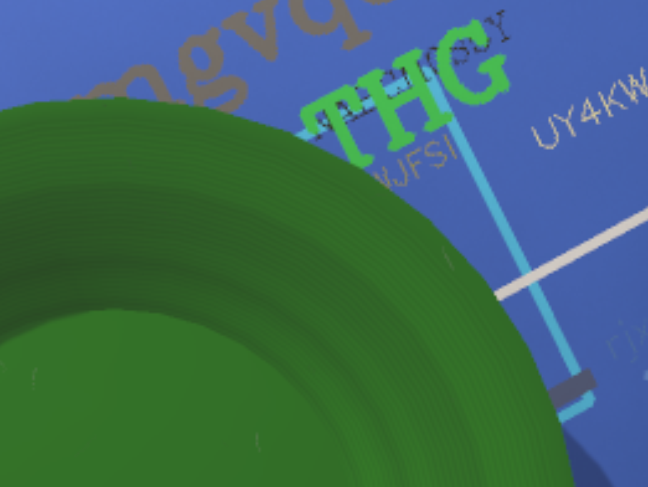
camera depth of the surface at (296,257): 18.7 centimeters.
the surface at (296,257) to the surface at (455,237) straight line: 3.4 centimeters.
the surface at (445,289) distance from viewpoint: 18.8 centimeters.
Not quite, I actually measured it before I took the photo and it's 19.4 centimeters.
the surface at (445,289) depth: 19.4 centimeters.
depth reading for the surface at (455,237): 21.4 centimeters.
